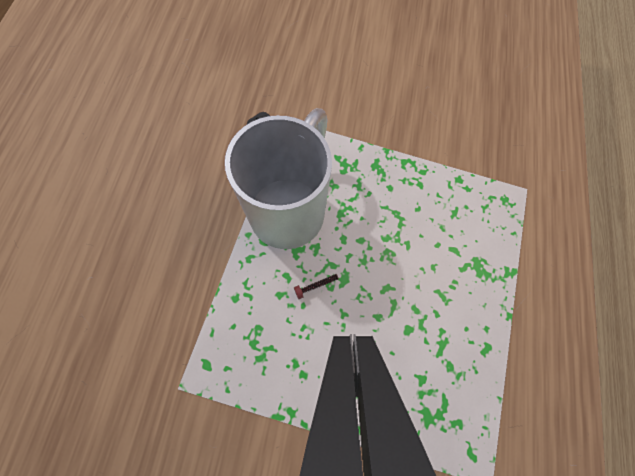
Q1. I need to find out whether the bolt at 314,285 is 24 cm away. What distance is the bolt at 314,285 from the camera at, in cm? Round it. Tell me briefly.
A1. Estimated at 27 cm.

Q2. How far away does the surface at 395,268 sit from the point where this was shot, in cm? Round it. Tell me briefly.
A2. Close to 29 cm.

